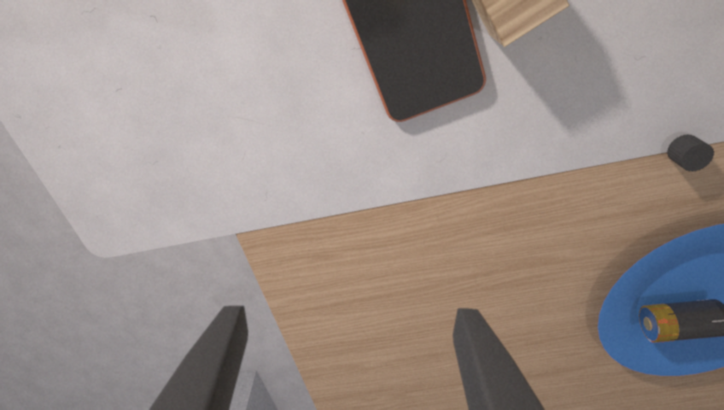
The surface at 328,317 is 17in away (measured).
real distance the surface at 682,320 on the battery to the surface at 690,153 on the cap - 6in
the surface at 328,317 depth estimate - 17in
